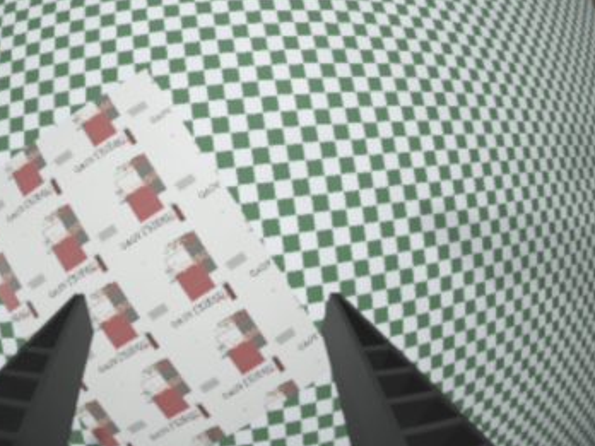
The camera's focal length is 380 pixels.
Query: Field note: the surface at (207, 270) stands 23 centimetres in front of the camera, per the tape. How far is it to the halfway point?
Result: Going by the figure you gave, it's 11.5 centimetres.
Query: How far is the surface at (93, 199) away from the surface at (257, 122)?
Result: 11.7 centimetres
